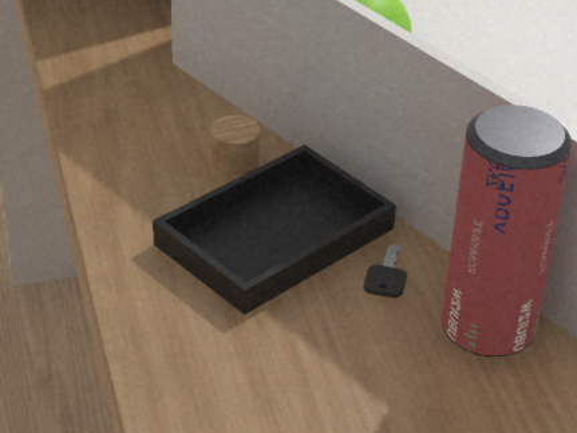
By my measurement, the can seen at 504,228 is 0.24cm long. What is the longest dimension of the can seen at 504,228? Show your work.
0.24cm can't be right, so I'll go by the picture.
Distance from the camera ≈ 74.0 cm
Edge pixels: (487, 355), (523, 107)
Size in the image = √((523 − 487)² + (355 − 107)²) = 251 px
Focal length ≈ 1420 px
Physical size = distance from the camera × size in the image ÷ focal length = 74.0 × 251 ÷ 1420 = 13.1 cm
